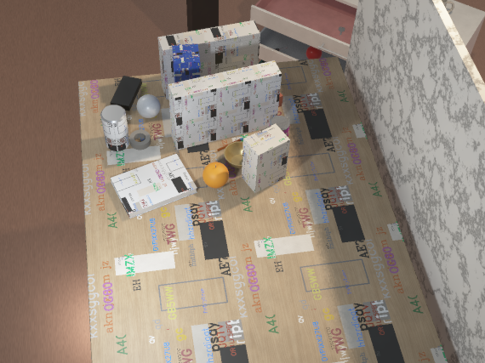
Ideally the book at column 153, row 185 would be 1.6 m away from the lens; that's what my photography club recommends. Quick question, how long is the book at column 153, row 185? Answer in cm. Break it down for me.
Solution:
Distance from the camera ≈ 186.1 cm
Opposite edges: (119, 198), (187, 172)
Span in pixels = √((187 − 119)² + (198 − 172)²) = 73 px
Focal length ≈ 710 px
Physical span = distance from the camera × span in pixels ÷ focal length = 186.1 × 73 ÷ 710 = 19.1 cm
